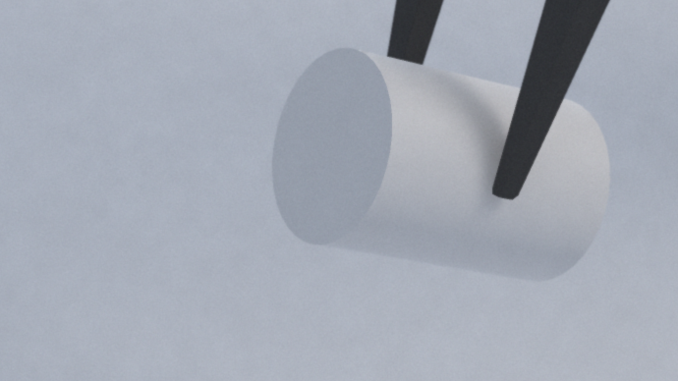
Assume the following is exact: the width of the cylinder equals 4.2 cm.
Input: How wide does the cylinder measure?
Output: 4.2 cm
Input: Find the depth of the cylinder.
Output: approximately 46.9 cm
